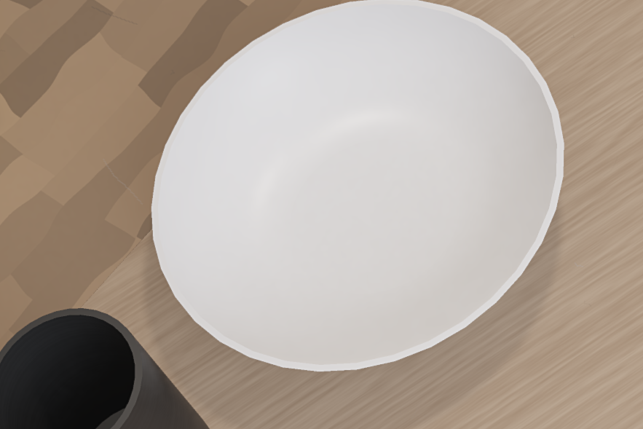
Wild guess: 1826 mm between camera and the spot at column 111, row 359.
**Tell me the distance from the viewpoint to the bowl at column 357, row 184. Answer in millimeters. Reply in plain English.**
It's 932 mm away.

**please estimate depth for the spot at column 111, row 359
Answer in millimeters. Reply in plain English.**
Its depth is about 870 mm.

